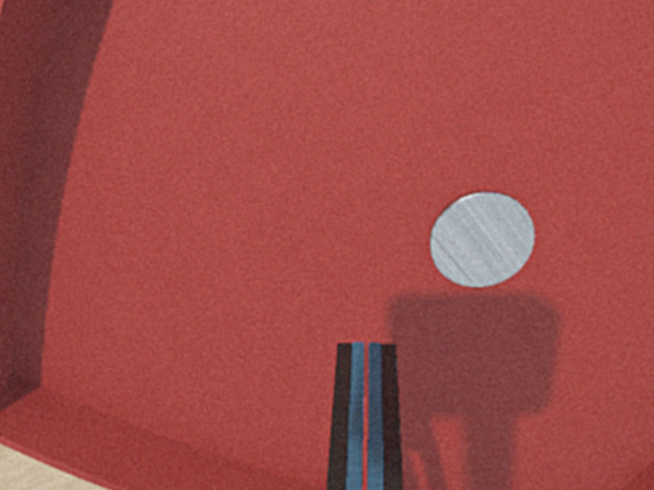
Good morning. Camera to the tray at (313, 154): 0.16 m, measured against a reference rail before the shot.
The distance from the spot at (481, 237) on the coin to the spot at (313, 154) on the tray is 0.06 m.
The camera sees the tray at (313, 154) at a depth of 0.16 m.
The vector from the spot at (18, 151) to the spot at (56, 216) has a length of 0.03 m.
